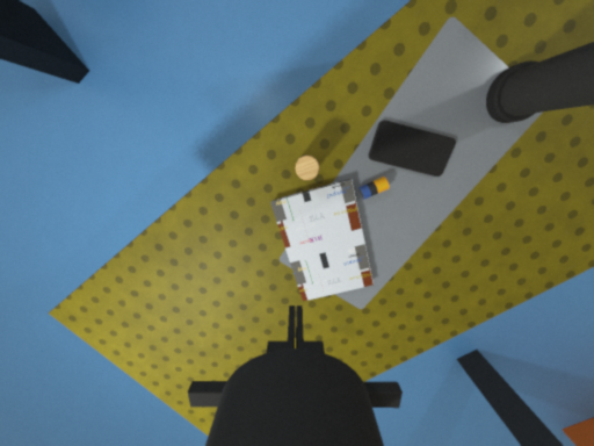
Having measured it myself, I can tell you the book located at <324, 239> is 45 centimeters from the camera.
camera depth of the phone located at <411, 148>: 40.3 centimeters
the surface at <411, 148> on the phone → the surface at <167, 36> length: 136.7 centimeters
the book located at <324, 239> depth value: 45 centimeters
